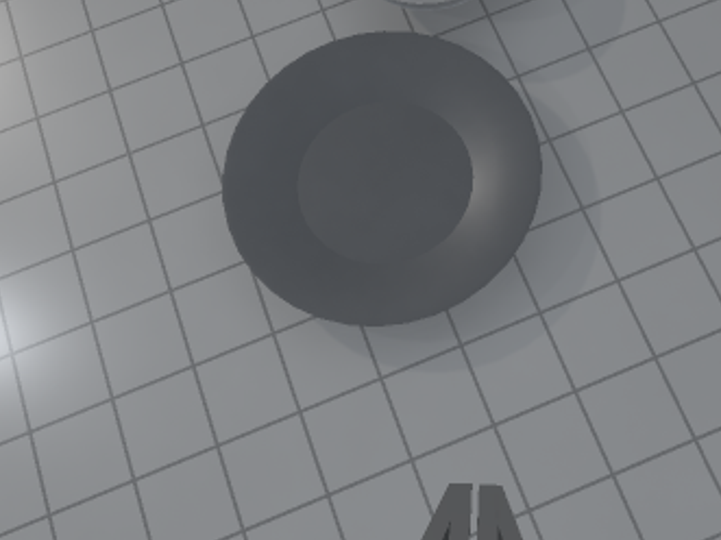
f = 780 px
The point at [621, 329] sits 393 mm from the camera.
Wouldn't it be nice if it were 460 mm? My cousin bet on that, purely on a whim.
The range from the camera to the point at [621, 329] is 393 mm.
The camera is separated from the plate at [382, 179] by 441 mm.
